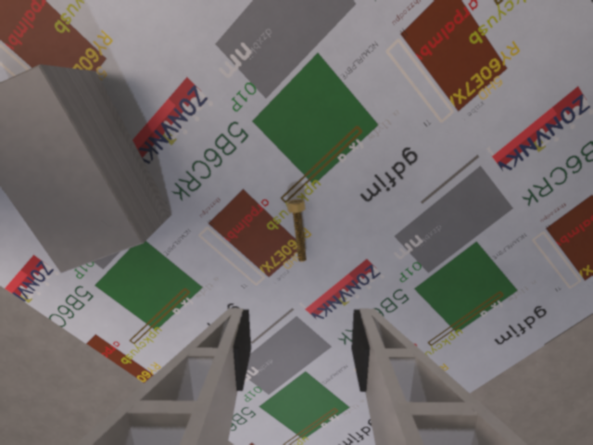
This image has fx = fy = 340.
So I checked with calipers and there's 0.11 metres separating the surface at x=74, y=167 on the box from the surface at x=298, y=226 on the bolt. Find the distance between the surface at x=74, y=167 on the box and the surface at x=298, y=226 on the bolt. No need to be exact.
0.11 metres
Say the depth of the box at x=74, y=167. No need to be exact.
roughly 0.15 metres
